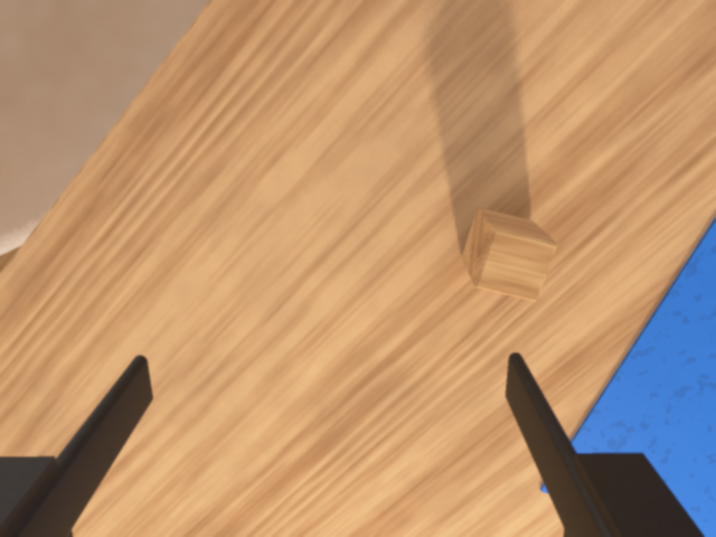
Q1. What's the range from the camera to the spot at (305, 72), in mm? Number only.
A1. 301

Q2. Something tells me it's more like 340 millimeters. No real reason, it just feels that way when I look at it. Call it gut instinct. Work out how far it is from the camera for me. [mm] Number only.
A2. 301

